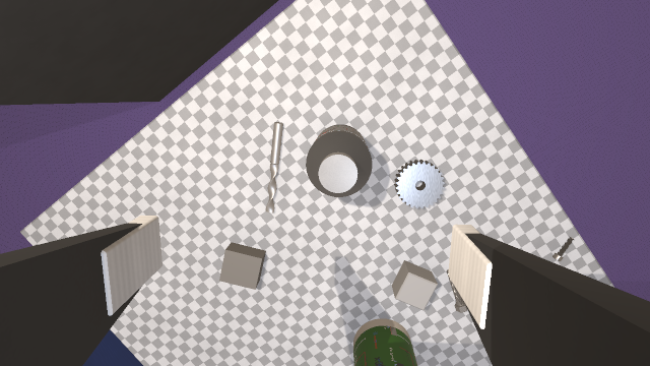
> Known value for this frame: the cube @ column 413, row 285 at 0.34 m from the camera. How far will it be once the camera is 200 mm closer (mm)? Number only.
140
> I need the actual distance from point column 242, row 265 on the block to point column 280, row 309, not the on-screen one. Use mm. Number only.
65
